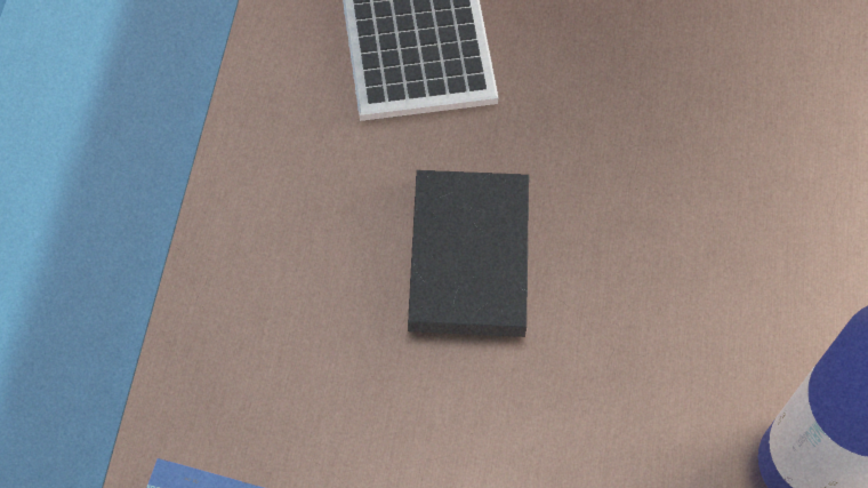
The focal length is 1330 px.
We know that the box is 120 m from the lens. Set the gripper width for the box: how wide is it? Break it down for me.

120 m can't be right, so I'll go by the picture.
Distance from the camera ~ 115.7 cm
Edge pixels: (412, 250), (527, 255)
Size in the image = sqrt((527 - 412)**2 + (255 - 250)**2) = 115 px
True size = distance from the camera * size in the image / focal length = 115.7 * 115 / 1330 = 10.0 cm
